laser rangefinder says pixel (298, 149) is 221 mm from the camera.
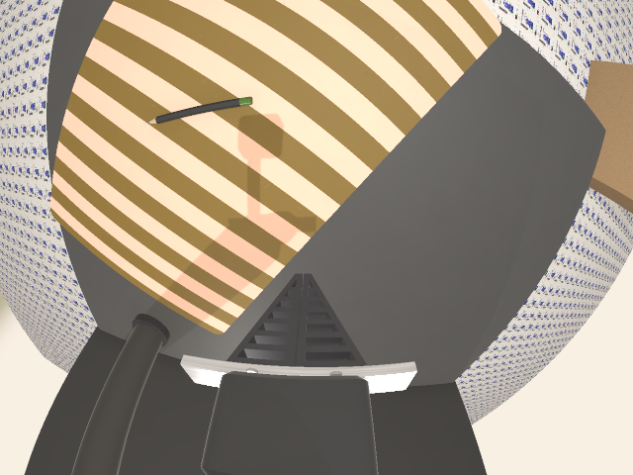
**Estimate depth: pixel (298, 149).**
221 mm

